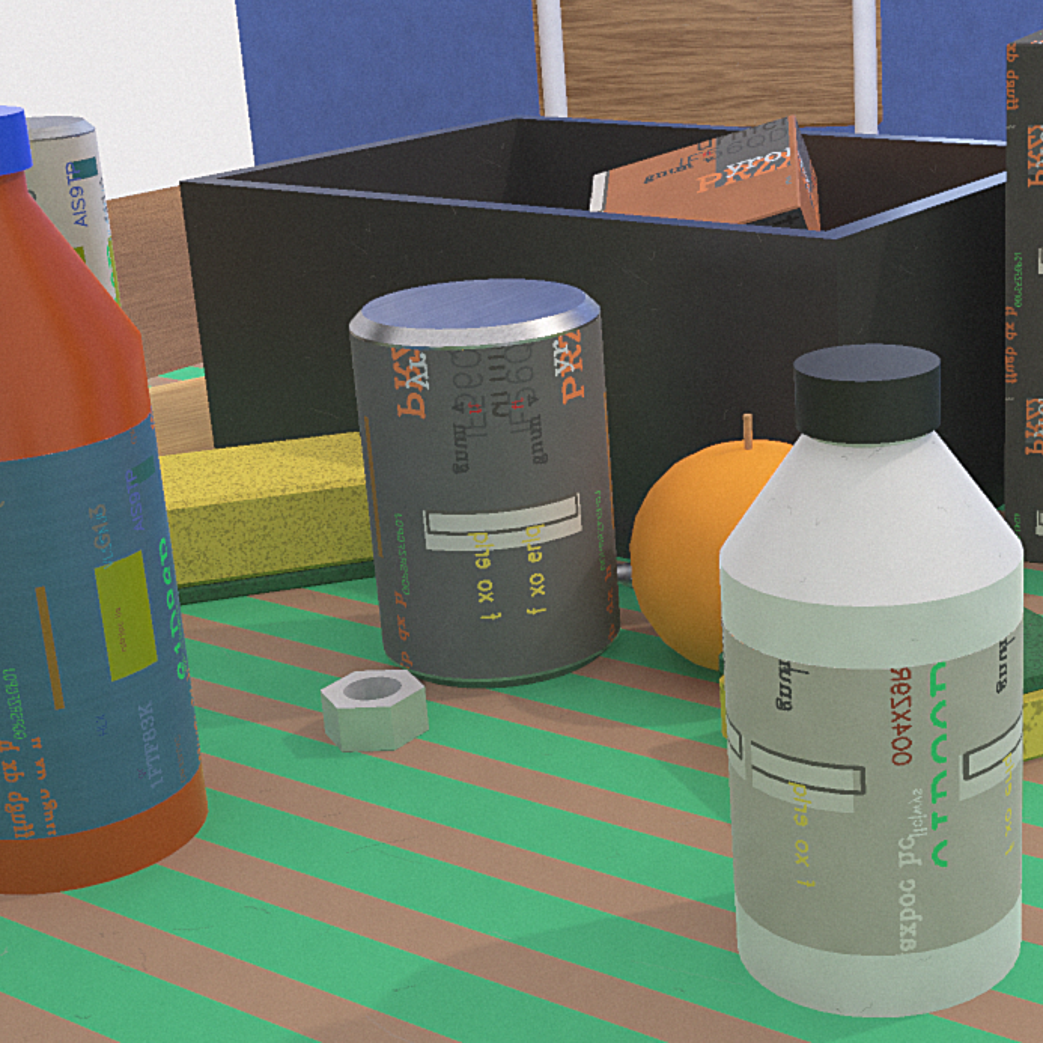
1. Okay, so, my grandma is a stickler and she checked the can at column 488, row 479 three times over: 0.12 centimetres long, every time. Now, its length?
About 12.3 centimetres, going by the photo. Is 0.12 centimetres a typo?
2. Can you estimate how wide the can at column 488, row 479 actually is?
7.1 centimetres
